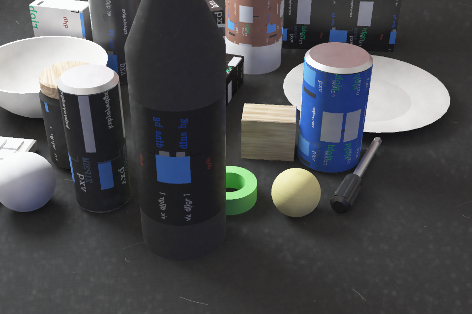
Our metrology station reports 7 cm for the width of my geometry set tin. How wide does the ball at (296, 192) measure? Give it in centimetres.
4.4 cm
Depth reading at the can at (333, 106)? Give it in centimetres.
61.3 cm
